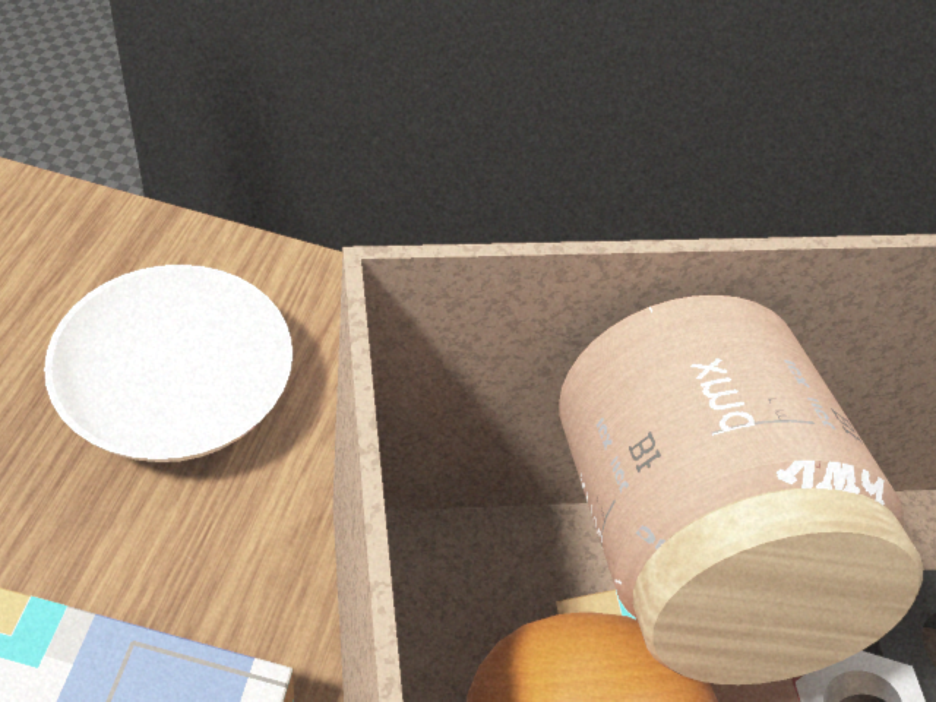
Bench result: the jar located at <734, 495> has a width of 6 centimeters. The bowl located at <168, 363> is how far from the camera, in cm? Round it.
Approx. 37 centimeters.
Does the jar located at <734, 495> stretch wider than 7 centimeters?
Nope.
